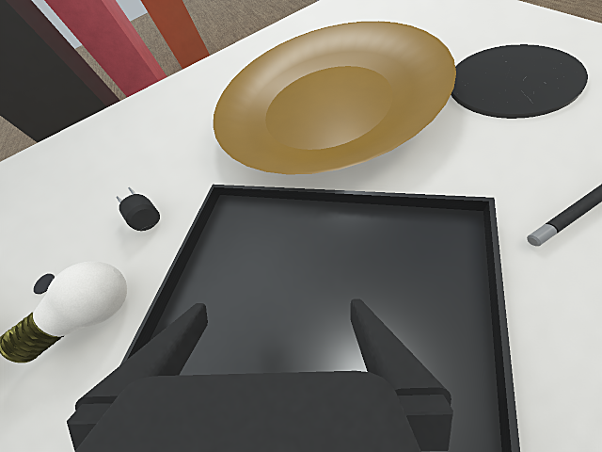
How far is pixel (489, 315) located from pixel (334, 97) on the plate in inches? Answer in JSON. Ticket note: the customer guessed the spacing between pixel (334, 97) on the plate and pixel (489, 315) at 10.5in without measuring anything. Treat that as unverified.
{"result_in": 8.9}

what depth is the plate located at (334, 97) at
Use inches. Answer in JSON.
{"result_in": 10.6}

